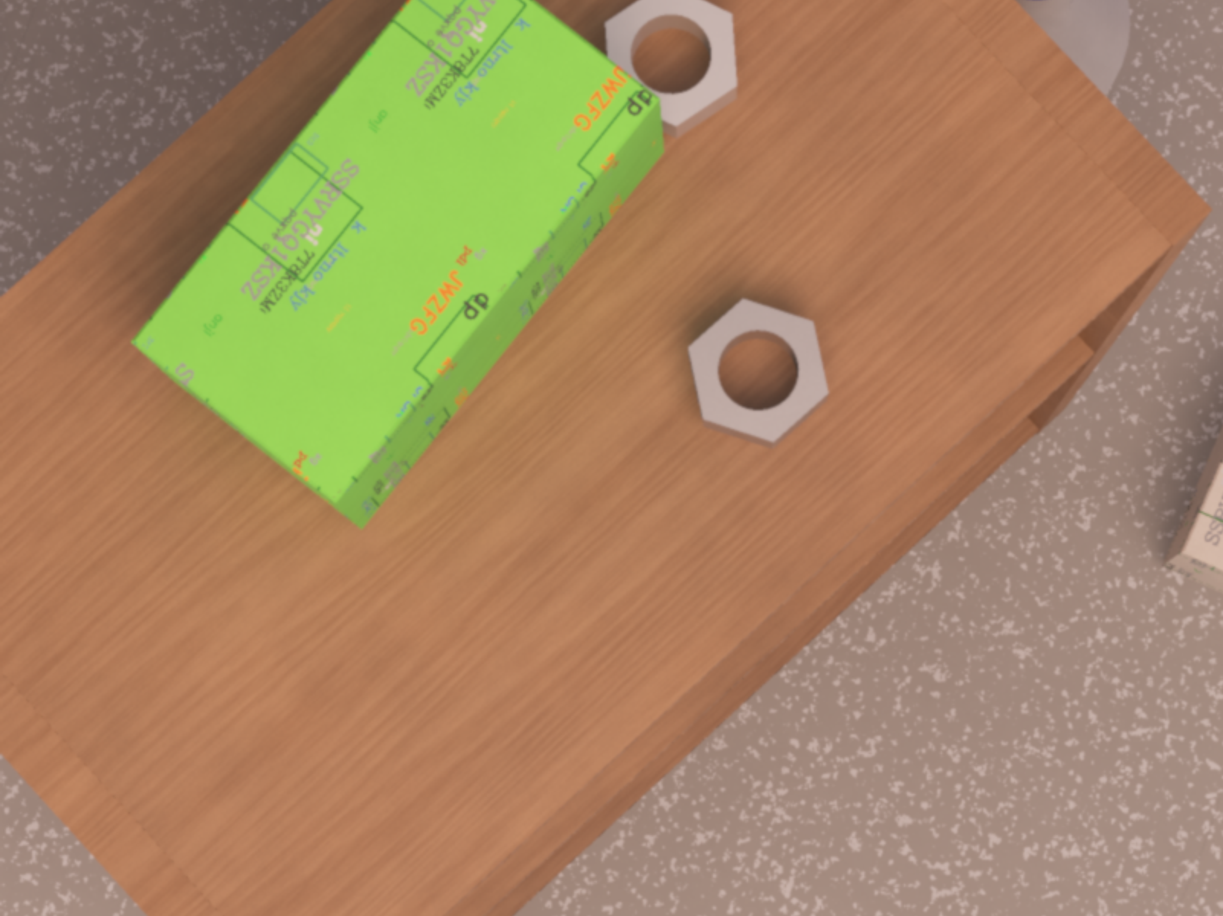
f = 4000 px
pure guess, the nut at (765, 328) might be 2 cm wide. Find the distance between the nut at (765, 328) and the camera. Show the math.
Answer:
Physical size ≈ 3.2 cm
Edges: (695, 387), (820, 360)
Size in the image = √((820 − 695)² + (387 − 360)²) = 128 px
Depth = focal length × physical size ÷ size in the image = 4000 × 3.2 ÷ 128 = 100.0 cm
